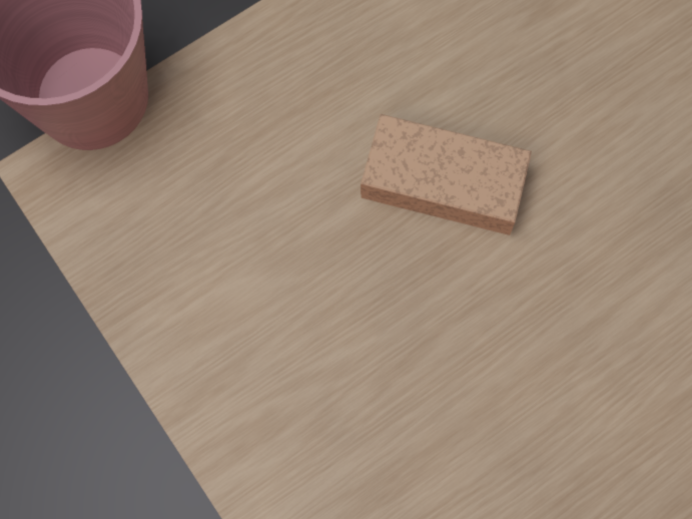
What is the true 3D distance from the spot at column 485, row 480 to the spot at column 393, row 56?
approximately 213 millimetres
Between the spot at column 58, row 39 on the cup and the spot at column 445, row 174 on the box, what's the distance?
approximately 201 millimetres
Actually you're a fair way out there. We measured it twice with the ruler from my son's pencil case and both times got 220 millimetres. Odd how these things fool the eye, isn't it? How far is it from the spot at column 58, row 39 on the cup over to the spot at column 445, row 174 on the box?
220 millimetres
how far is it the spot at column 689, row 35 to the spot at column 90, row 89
approximately 330 millimetres
